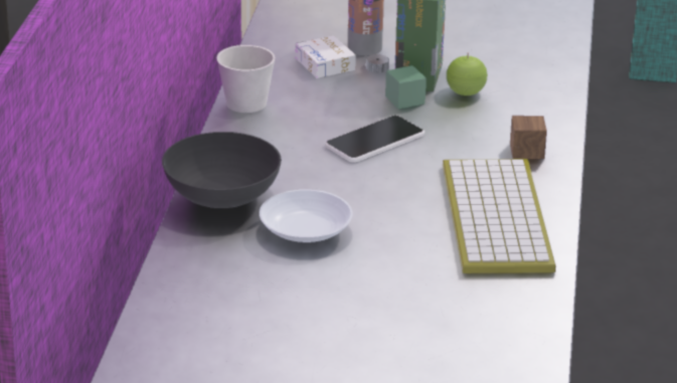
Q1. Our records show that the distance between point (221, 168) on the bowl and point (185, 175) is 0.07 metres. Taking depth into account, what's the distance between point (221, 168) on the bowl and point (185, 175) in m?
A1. 0.07 metres

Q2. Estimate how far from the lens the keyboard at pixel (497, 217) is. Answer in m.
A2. 3.1 metres

